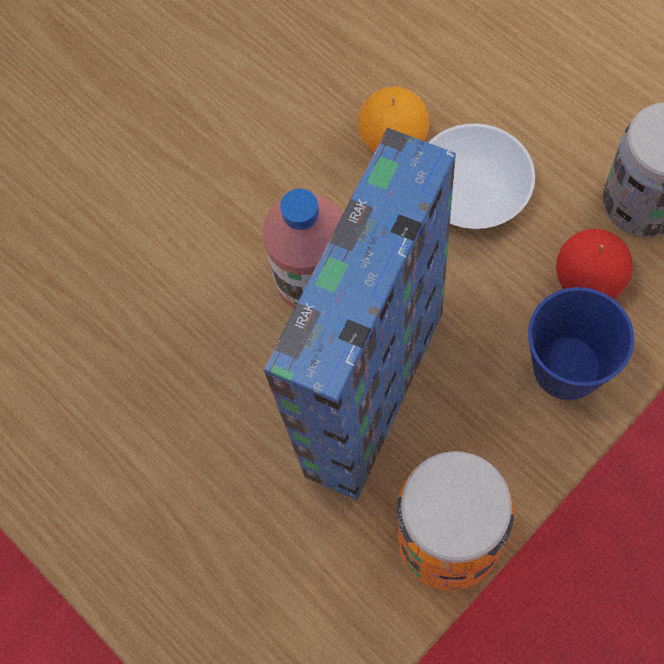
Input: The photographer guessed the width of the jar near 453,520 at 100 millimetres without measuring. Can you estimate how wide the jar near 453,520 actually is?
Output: 83 millimetres.
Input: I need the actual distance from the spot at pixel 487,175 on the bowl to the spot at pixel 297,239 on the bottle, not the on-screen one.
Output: 235 millimetres.
